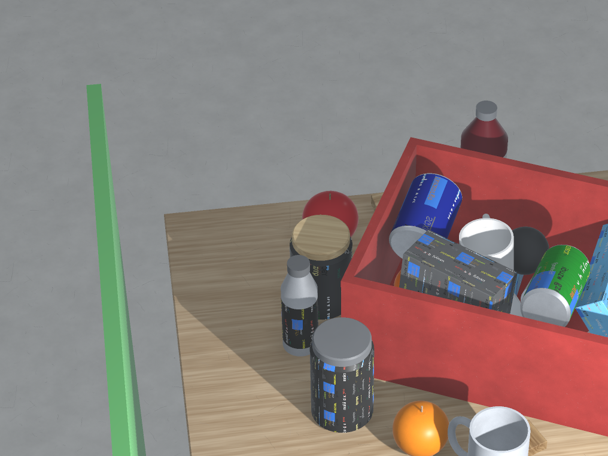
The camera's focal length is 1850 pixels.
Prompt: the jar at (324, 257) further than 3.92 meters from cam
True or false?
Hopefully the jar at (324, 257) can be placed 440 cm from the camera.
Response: false

